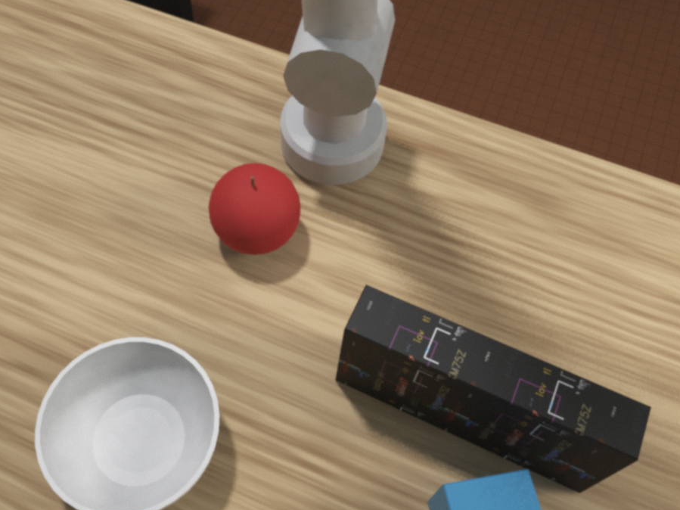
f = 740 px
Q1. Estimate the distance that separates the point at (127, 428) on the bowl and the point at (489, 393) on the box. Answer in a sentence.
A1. The vector from the point at (127, 428) on the bowl to the point at (489, 393) on the box has a length of 24.3 cm.

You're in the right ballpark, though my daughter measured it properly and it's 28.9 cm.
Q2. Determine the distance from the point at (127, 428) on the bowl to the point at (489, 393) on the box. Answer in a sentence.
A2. Taking depth into account, the point at (127, 428) on the bowl and the point at (489, 393) on the box are 28.9 cm apart.

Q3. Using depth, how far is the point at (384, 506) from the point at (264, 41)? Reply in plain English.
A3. Straight-line distance, the point at (384, 506) to the point at (264, 41): 190 cm.

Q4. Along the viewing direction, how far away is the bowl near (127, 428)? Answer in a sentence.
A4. The distance between the lens and the bowl near (127, 428) is 59.6 cm.

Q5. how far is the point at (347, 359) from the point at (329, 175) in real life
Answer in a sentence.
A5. Measured point to point, the point at (329, 175) and the point at (347, 359) are 20.3 cm apart.

